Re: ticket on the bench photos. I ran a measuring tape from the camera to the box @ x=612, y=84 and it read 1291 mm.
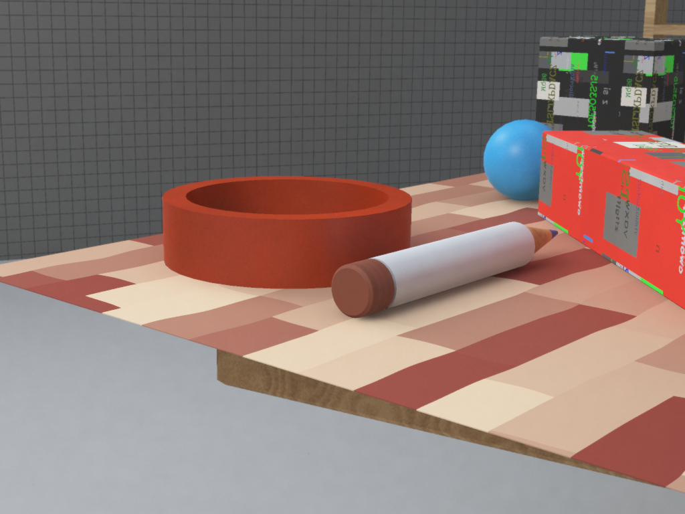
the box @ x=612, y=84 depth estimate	1291 mm
